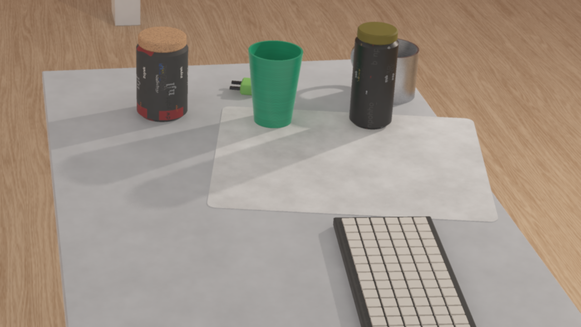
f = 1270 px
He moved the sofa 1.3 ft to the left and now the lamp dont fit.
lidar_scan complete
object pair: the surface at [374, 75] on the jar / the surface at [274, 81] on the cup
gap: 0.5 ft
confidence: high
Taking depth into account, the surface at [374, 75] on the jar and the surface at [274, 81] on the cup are 0.5 ft apart.
